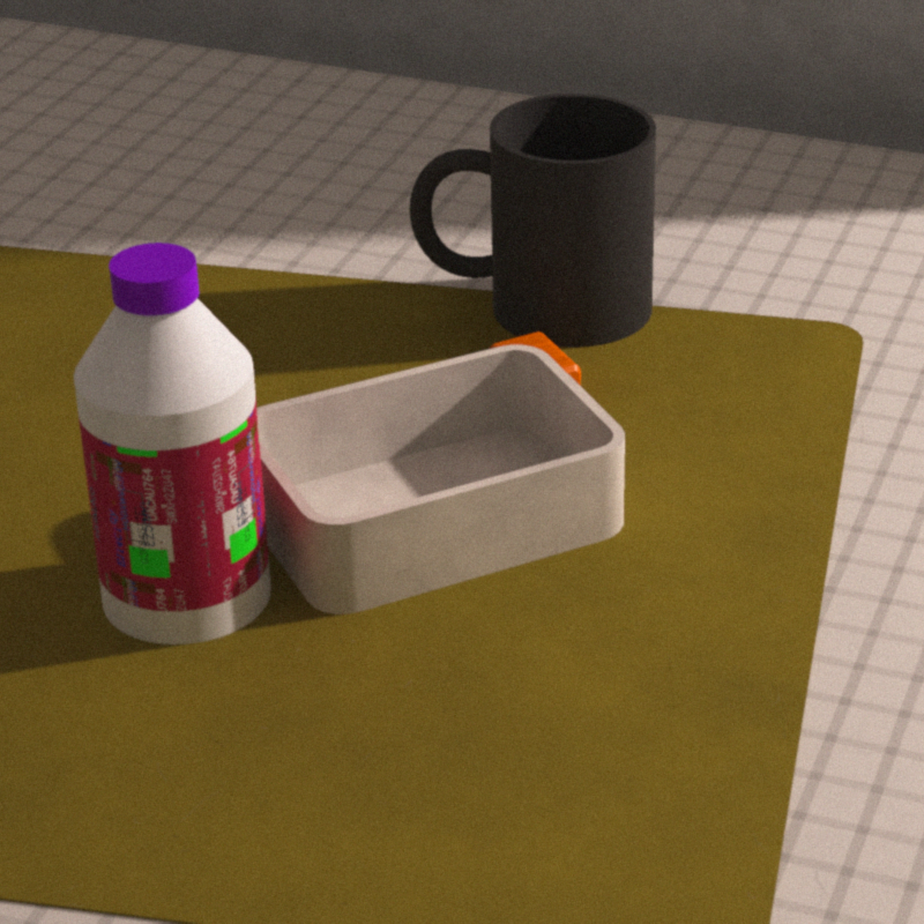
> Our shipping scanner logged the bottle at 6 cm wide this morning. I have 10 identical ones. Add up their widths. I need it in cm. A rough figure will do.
That comes to 60 cm.
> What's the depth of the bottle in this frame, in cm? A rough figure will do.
The depth is 82 cm.
